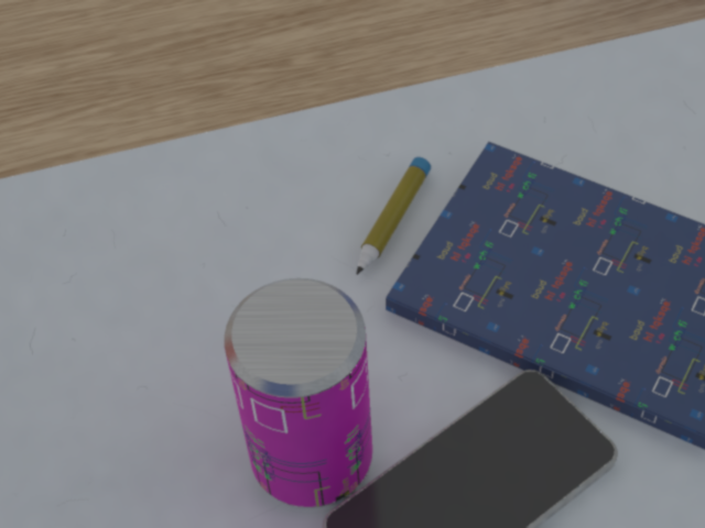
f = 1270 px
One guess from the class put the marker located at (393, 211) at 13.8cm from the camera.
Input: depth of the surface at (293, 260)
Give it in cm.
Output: 76.3
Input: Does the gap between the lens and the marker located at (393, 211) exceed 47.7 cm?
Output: yes
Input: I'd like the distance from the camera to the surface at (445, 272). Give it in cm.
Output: 73.8
